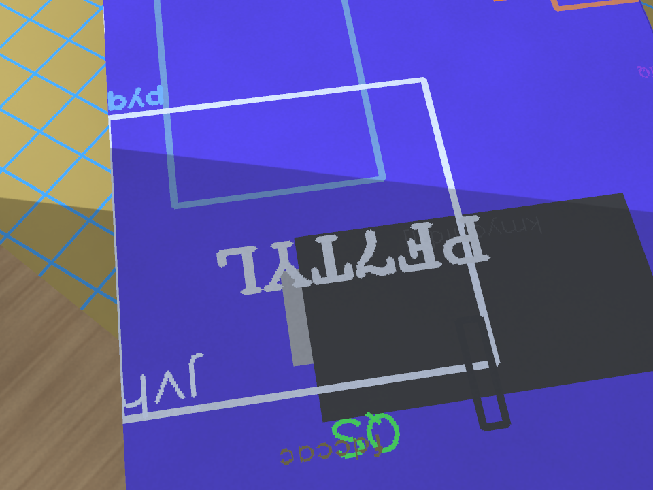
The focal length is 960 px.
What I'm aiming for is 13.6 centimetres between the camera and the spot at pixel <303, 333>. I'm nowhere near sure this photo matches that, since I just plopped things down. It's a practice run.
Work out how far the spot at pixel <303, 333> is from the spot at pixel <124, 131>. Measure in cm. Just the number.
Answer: 6.9
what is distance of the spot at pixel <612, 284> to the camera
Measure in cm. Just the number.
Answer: 20.7
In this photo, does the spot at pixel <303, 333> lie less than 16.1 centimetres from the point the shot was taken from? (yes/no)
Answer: no
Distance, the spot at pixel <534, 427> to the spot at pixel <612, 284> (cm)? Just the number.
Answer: 3.8
